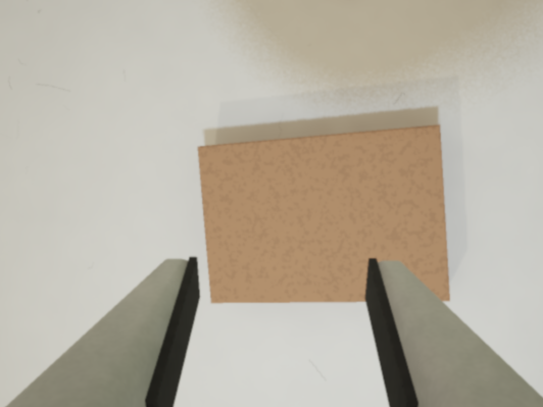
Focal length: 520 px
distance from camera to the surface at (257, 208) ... 11.6 inches
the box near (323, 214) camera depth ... 11.2 inches
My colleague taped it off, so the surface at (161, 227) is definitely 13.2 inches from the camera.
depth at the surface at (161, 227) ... 13.2 inches
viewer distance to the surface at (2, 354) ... 14.9 inches
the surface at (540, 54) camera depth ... 10.6 inches
